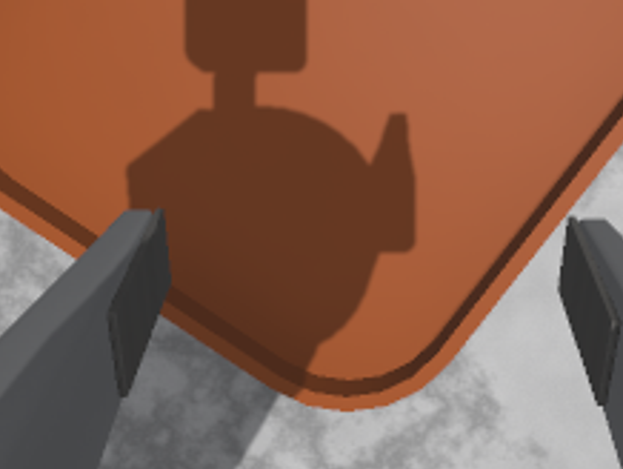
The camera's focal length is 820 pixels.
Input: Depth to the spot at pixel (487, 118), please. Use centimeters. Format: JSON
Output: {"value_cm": 32.9}
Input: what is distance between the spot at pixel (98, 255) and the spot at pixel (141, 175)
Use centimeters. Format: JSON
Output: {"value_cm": 24}
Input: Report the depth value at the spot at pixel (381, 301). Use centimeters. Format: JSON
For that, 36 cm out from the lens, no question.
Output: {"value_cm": 36}
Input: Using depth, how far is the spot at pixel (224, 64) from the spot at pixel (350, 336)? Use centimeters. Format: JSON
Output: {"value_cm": 12.9}
